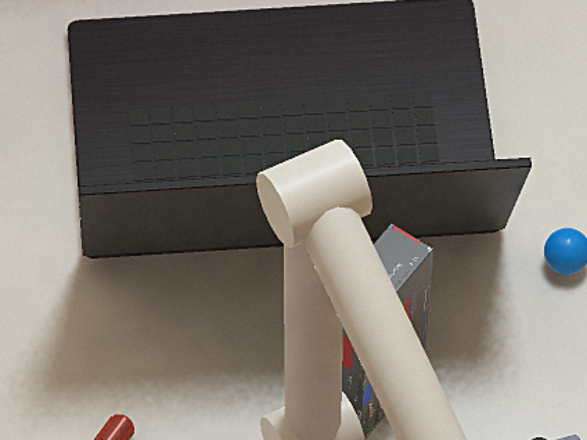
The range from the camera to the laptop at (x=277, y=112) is 3.3 m.
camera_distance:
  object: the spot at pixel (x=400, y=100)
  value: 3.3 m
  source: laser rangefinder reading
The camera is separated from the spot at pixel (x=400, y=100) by 3.3 m.
